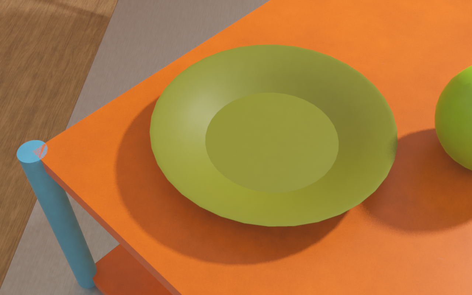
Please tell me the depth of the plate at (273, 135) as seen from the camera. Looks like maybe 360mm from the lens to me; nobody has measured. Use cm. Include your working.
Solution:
Real size ≈ 15.4 cm
Edges: (150, 135), (396, 135)
Size in pixels = 396 − 150 = 246 px
Focal length ≈ 550 px
Depth = focal length × real size ÷ size in pixels = 550 × 15.4 ÷ 246 = 34.4 cm
